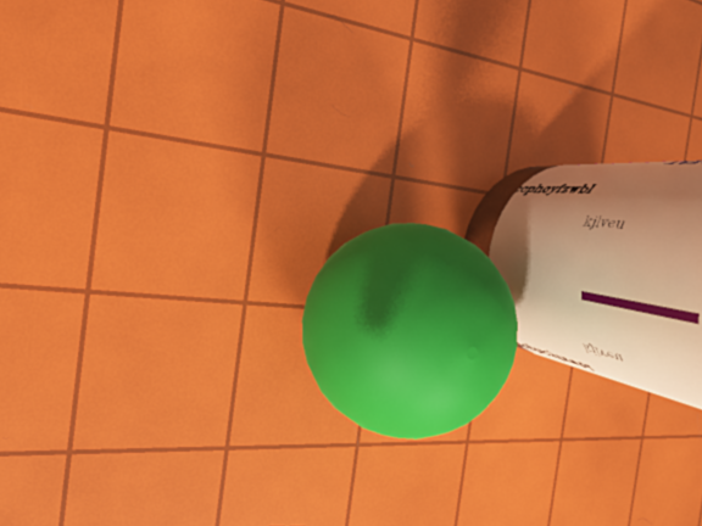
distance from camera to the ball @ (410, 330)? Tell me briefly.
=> 6 inches or so.
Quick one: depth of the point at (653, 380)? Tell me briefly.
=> The depth is 7 inches.
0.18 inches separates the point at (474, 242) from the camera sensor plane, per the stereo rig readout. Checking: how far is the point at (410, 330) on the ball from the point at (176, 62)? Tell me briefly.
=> 4 inches
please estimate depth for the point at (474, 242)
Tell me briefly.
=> That 0.18 inches doesn't fit this picture. I'd estimate 9 inches.
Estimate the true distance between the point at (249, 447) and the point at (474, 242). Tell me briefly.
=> My estimate is 4 inches.
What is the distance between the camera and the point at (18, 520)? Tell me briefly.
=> Around 7 inches.
